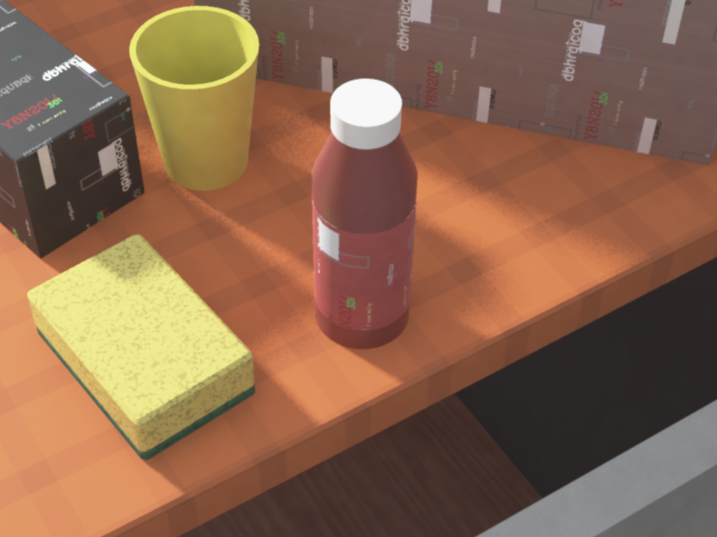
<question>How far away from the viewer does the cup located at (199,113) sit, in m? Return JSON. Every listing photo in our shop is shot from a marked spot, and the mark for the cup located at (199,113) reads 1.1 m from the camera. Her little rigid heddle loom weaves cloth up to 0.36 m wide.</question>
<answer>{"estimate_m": 1.1}</answer>
